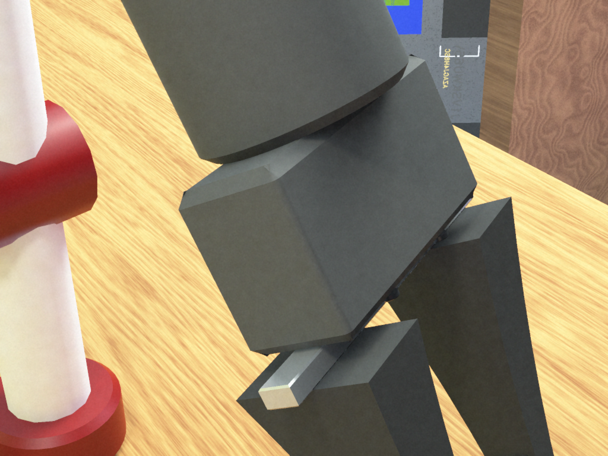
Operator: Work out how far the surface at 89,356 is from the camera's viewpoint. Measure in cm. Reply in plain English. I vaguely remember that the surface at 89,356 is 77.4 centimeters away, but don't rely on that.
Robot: I'd estimate 63.4 centimeters.
